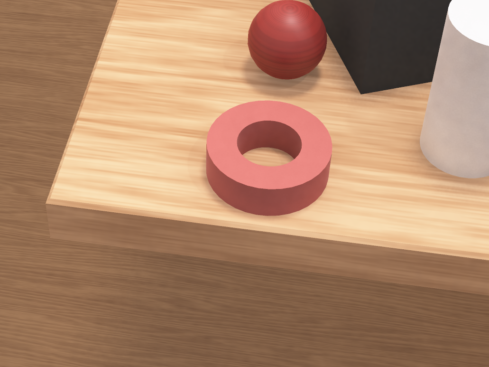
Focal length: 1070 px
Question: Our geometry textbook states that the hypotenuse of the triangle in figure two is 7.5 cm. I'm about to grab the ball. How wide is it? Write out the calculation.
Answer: Depth ≈ 56.8 cm
Edge pixels: (259, 67), (315, 11)
Size in pixels = √((315 − 259)² + (67 − 11)²) = 79 px
Real size = depth × size in pixels ÷ focal length = 56.8 × 79 ÷ 1070 = 4.2 cm
